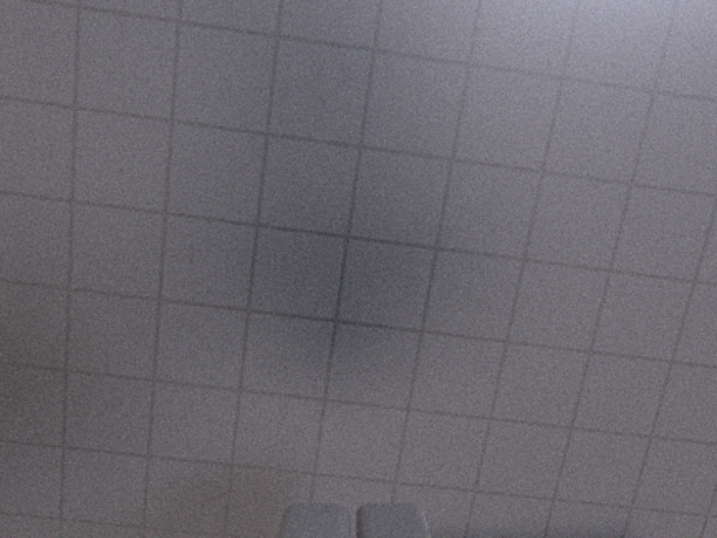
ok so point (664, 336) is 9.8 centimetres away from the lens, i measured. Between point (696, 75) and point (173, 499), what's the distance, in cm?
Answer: 8.5
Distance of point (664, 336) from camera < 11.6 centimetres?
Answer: yes
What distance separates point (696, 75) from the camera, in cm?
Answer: 8.9
